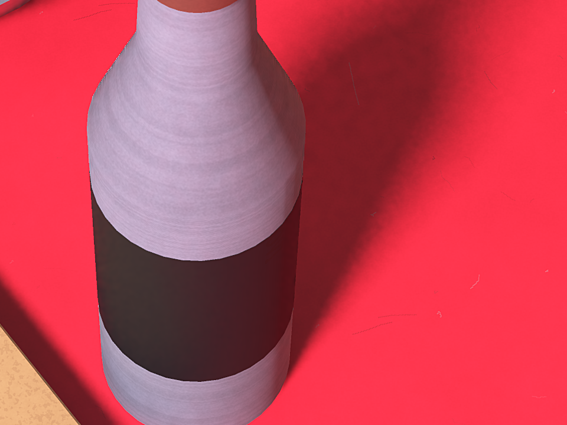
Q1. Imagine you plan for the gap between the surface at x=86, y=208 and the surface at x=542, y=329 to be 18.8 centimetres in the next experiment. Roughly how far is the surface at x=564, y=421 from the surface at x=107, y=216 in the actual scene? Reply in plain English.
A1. I'd say 18.3 centimetres.

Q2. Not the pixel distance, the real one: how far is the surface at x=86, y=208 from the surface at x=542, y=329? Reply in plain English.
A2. My estimate is 15.4 centimetres.

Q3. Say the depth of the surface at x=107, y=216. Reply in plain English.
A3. I'd say 73.2 centimetres.

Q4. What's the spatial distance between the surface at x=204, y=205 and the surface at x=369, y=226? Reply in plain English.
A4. approx 17 centimetres

